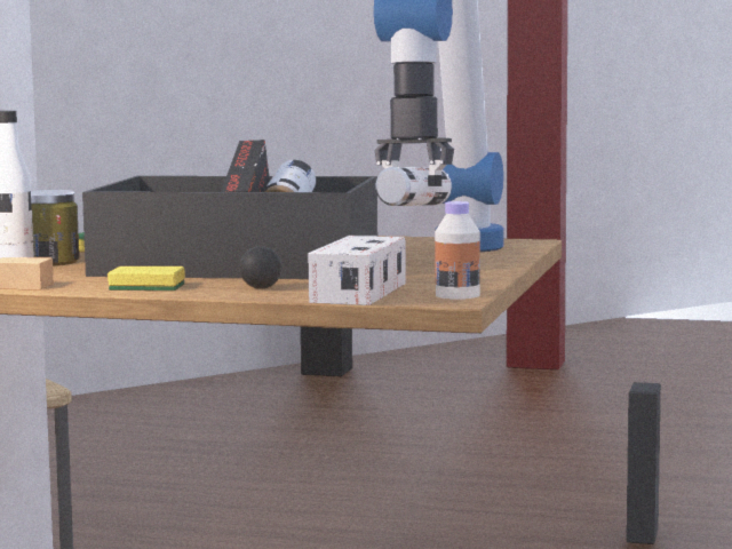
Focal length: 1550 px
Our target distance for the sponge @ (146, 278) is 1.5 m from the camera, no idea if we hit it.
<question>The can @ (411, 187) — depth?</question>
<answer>2.08 m</answer>
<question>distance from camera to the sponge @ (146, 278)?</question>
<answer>2.05 m</answer>
